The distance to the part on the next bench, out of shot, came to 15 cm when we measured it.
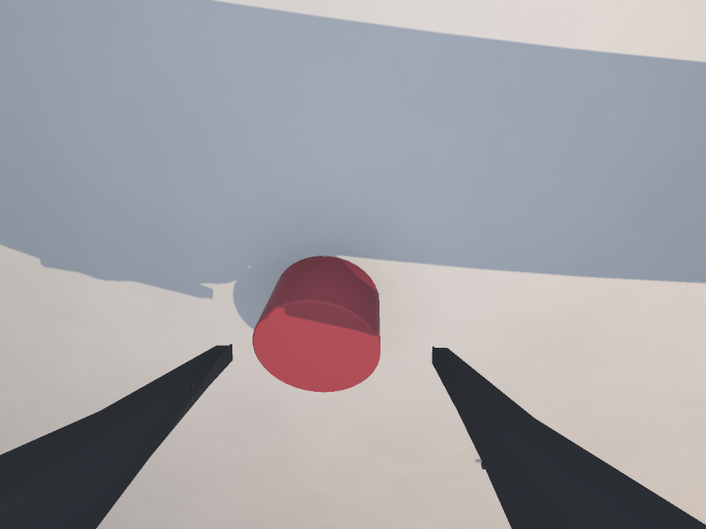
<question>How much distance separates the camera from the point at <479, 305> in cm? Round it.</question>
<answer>15</answer>
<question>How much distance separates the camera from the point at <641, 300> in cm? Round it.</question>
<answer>15</answer>
